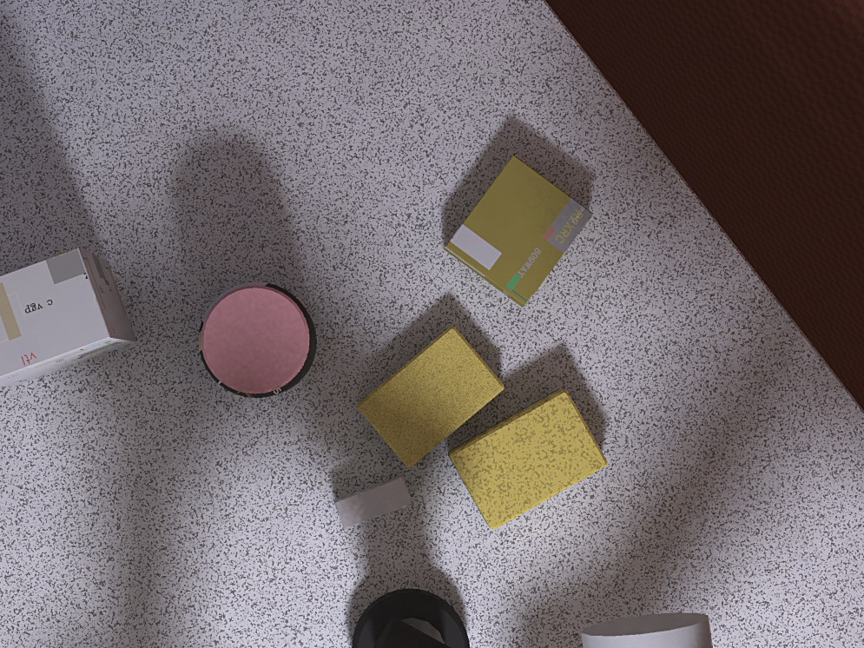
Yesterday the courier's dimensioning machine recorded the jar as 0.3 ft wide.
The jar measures 0.3 ft across.
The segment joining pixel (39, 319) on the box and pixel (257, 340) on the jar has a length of 0.6 ft.
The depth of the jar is 4.9 ft.
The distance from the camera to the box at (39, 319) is 4.7 ft.
